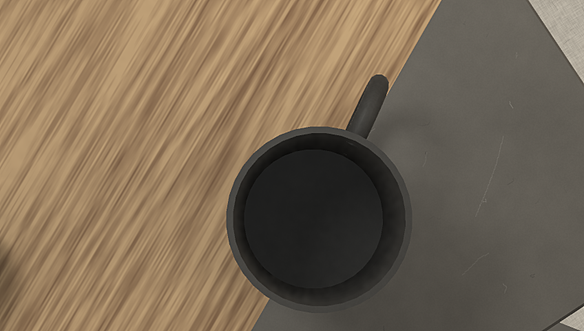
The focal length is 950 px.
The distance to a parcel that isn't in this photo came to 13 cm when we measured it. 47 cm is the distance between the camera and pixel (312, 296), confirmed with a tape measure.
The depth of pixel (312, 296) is 47 cm.
